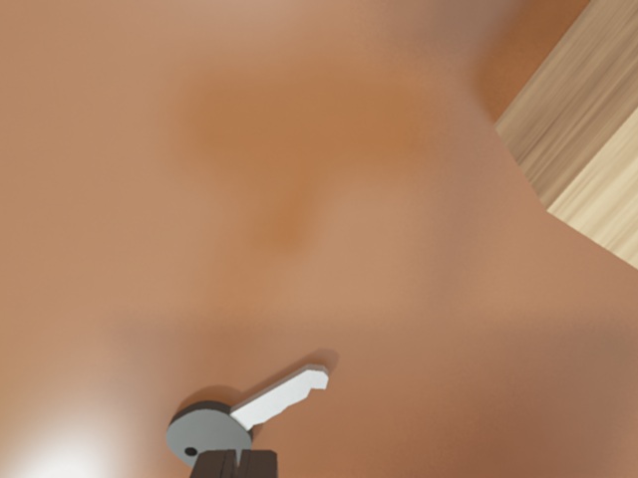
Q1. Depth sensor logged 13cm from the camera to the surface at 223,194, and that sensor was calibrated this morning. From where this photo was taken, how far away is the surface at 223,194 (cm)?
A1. 13cm

